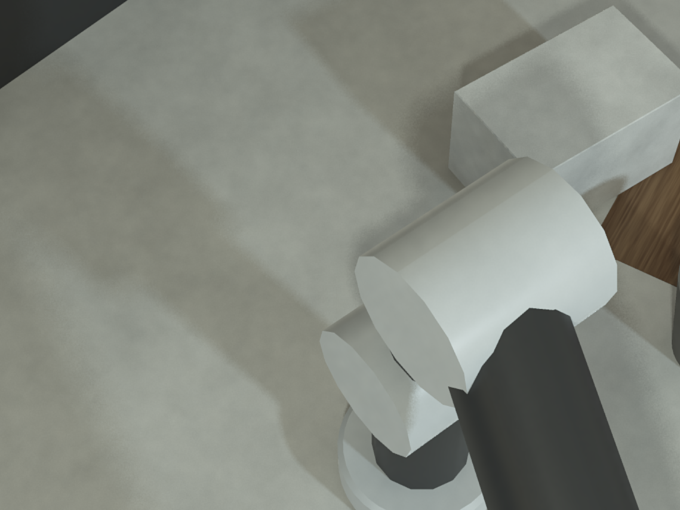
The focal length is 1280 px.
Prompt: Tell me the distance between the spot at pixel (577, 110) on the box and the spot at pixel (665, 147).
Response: 0.106 m

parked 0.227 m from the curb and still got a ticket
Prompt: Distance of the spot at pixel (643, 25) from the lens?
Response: 1.12 m

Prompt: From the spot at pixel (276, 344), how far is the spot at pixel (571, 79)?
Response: 0.299 m

